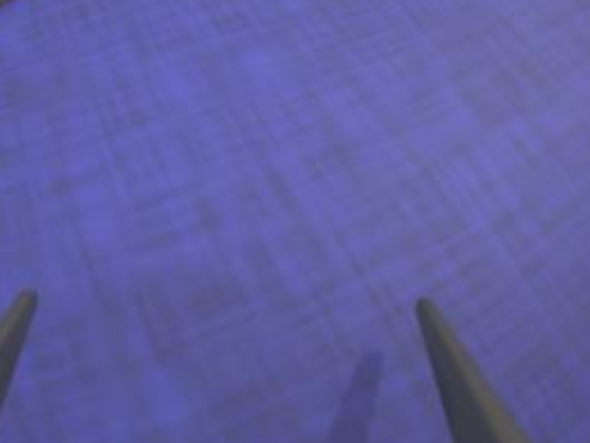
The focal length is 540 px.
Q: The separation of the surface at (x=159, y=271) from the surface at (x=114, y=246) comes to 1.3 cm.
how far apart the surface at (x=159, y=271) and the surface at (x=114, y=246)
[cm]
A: Straight line: 1.3 cm.
